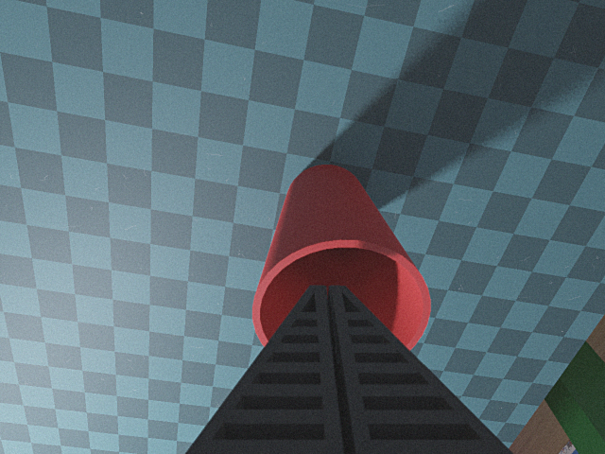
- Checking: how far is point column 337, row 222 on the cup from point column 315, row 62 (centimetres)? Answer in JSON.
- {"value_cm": 10.5}
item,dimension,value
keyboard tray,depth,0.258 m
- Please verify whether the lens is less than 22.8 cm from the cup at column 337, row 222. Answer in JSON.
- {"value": true}
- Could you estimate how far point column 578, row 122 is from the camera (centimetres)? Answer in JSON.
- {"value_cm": 23.2}
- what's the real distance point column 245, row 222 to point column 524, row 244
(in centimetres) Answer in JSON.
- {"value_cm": 18.9}
